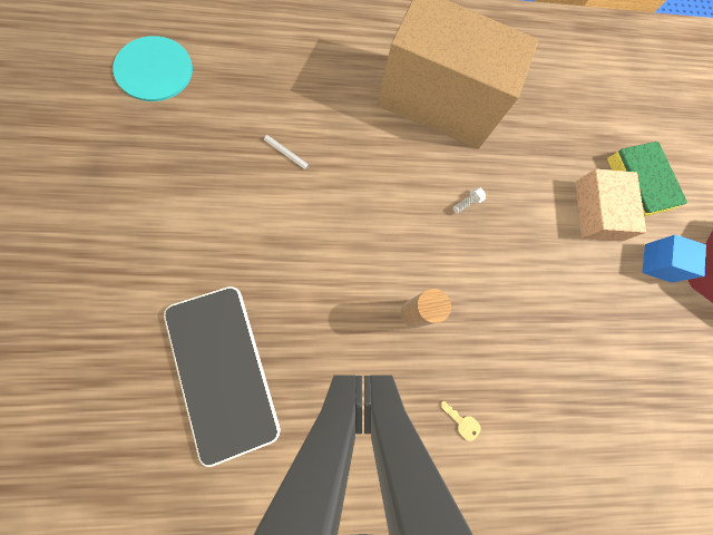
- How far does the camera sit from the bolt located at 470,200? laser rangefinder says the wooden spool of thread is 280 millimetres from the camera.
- 421 millimetres
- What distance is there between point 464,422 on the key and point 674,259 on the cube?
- 296 millimetres
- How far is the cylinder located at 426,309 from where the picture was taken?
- 324 millimetres
